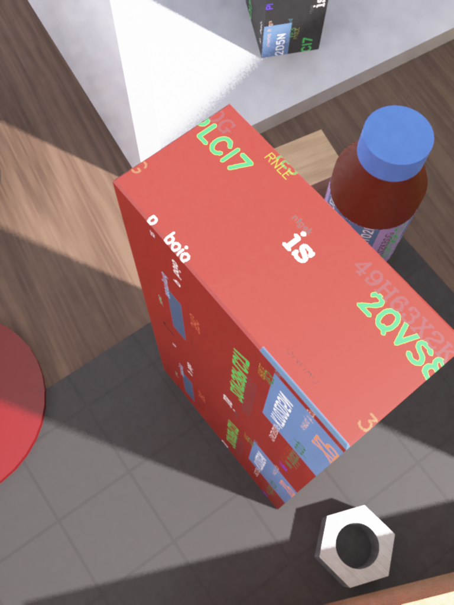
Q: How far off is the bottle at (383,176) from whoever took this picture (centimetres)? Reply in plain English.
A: It's 28.4 centimeters away.
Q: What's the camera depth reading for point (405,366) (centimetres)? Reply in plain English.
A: It's about 15.9 centimeters away.
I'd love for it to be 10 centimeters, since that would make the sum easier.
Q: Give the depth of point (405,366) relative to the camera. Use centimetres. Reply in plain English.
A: About 15.9 centimeters from the camera.
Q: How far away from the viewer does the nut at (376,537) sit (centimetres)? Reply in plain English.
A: About 30.8 centimeters from the camera.
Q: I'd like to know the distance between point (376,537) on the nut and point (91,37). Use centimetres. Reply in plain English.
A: About 27.6 centimeters.
